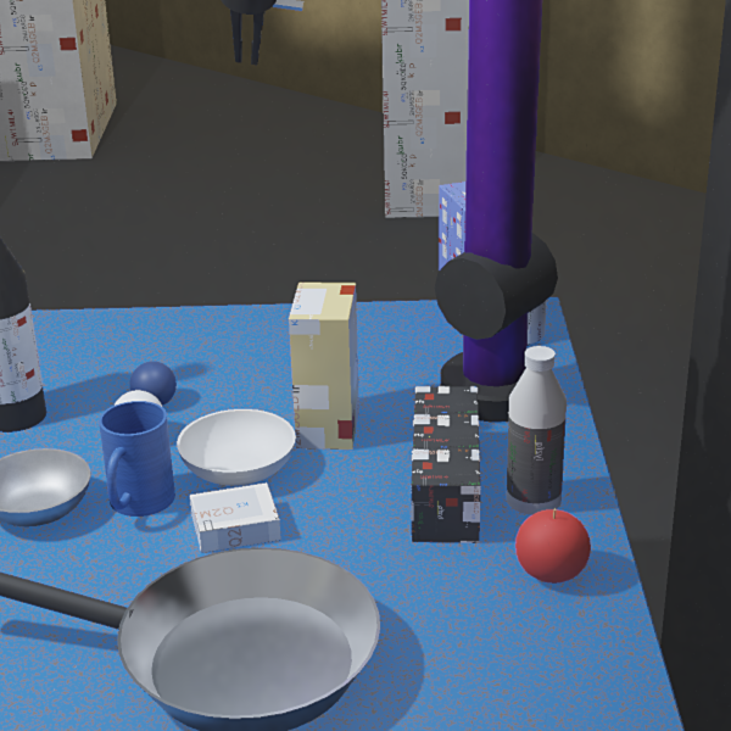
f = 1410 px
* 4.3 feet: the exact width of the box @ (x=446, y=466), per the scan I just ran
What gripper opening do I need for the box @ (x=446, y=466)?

I think there's been a mix-up: it looks like 0.2 feet, not 4.3 feet.

